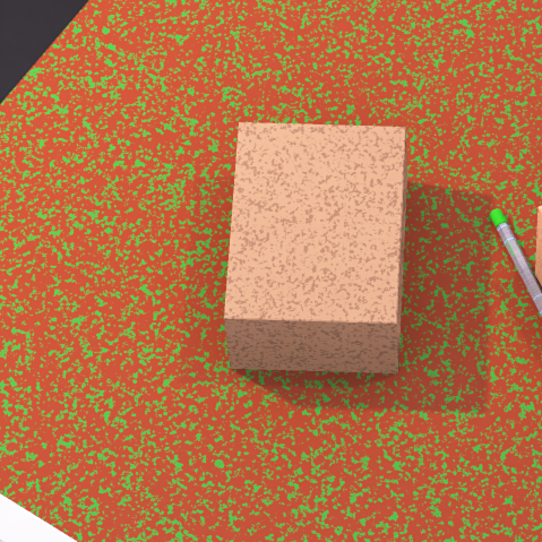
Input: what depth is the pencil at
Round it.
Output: Somewhere near 8 ft.
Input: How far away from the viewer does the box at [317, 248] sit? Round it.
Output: 7 ft from the camera.
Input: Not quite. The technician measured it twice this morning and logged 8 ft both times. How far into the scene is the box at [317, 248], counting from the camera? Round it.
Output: It's 8 ft away.
